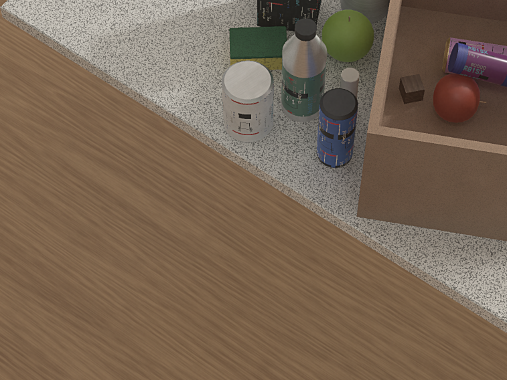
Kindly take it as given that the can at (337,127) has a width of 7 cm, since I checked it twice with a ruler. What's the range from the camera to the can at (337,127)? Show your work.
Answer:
Real span ~ 7.0 cm (your figure)
Edge pixels: (318, 126), (355, 129)
Apparent span = sqrt((355 - 318)**2 + (129 - 126)**2) = 37 px
Focal length ~ 1300 px
Distance = focal length * real span / apparent span = 1300 * 7.0 / 37 = 245.9 cm
